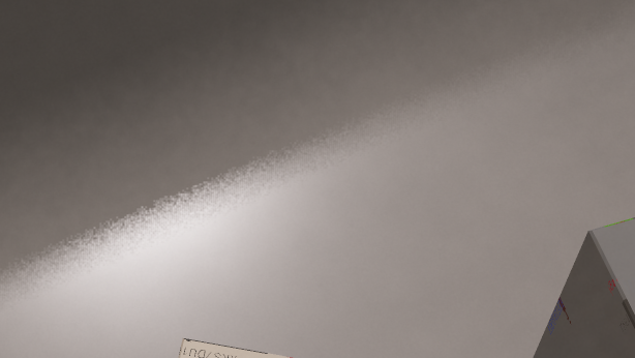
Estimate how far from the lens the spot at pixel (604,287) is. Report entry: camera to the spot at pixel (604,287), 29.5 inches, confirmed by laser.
It's 29.5 inches away.
